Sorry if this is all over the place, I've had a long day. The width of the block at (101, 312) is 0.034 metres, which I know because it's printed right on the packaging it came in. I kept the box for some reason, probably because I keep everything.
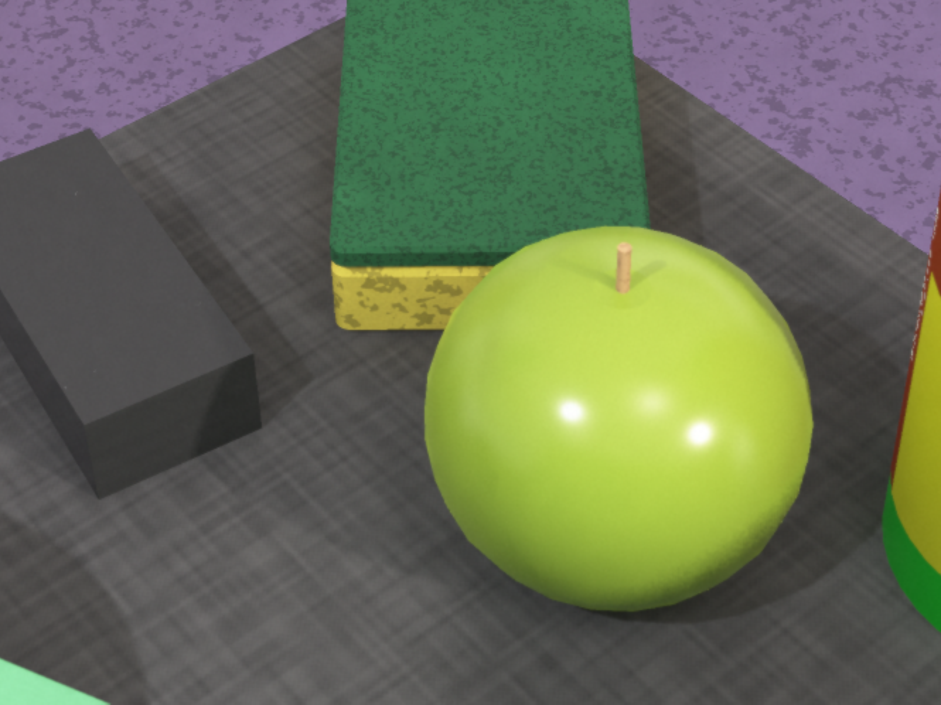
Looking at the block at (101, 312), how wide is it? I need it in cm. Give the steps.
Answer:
Actual size = 3.4 cm (given)
Answer: 3.4 cm
